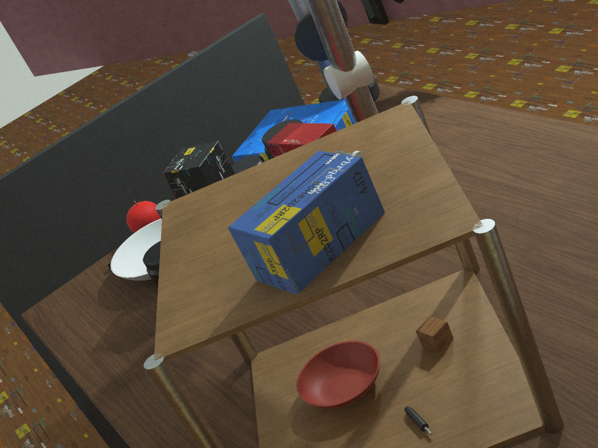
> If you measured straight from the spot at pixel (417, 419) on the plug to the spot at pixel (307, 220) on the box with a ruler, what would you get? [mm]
317 millimetres.
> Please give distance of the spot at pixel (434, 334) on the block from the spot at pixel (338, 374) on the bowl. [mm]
140 millimetres.
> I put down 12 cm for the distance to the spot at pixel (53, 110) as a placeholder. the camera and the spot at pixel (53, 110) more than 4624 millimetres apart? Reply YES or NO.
YES.
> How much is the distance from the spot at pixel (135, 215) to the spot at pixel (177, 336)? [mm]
829 millimetres.
